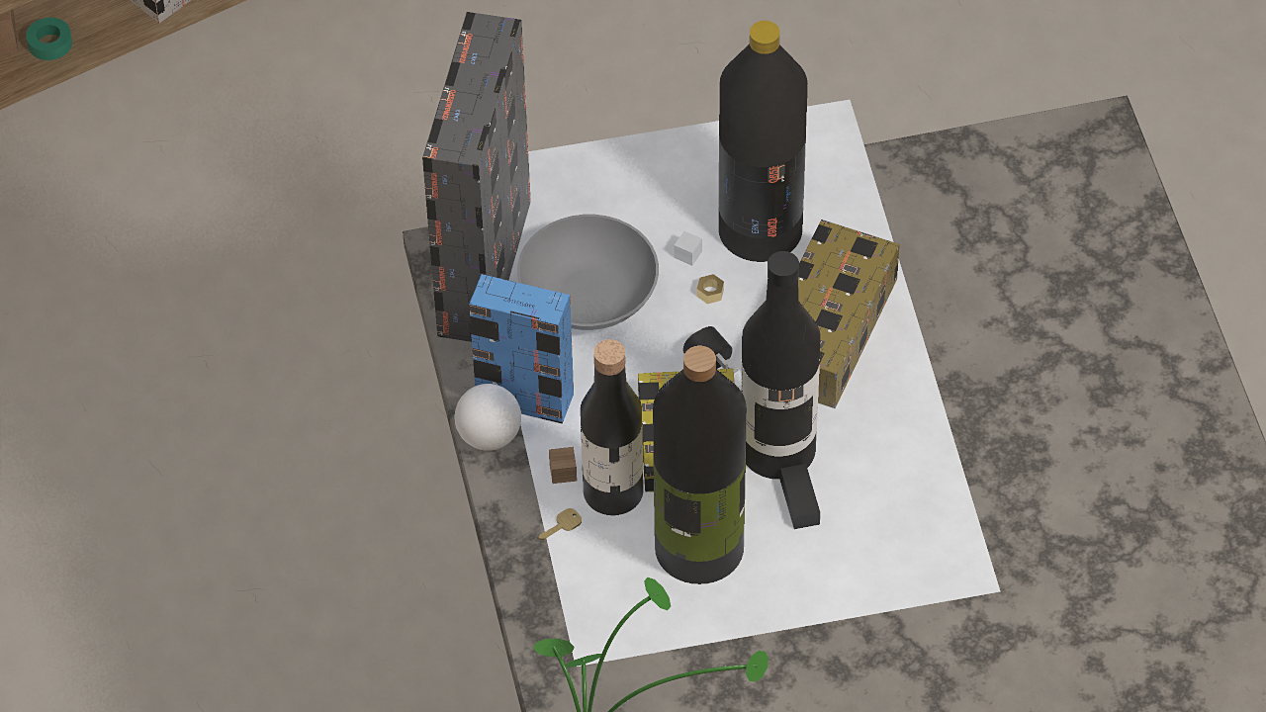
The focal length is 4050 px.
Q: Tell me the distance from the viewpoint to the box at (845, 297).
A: approximately 4.09 m
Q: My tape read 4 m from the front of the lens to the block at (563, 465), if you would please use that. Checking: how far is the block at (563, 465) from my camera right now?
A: 4 m
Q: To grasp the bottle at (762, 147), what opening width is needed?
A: approximately 0.09 m
